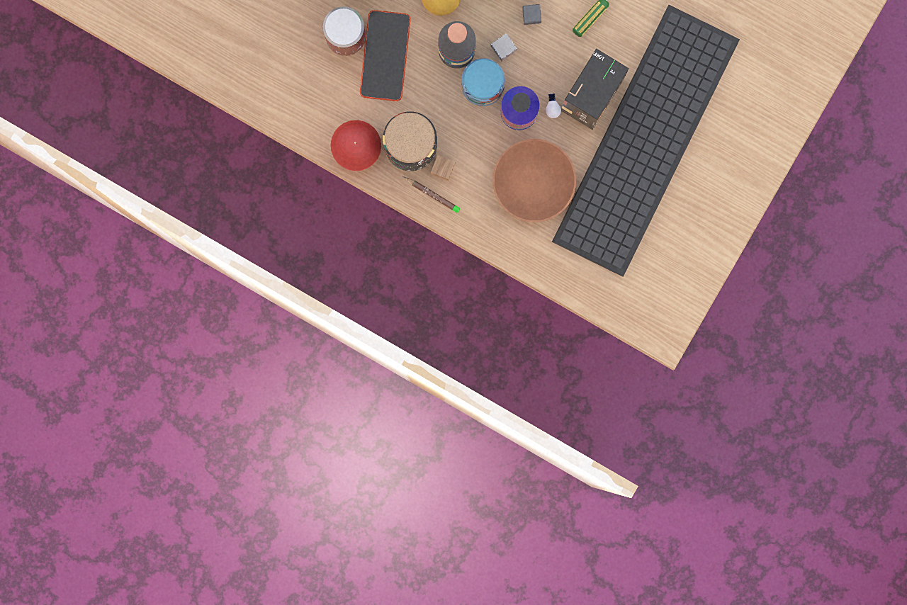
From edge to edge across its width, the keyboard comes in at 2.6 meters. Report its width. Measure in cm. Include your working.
2.6 meters can't be right, so I'll go by the picture.
Distance ≈ 532.8 cm
Edge pixels: (610, 123), (681, 158)
Apparent size = sqrt((681 - 610)^2 + (158 - 123)^2) = 79 px
Focal length ≈ 3260 px
Actual size = distance * apparent size / focal length = 532.8 * 79 / 3260 = 12.9 cm
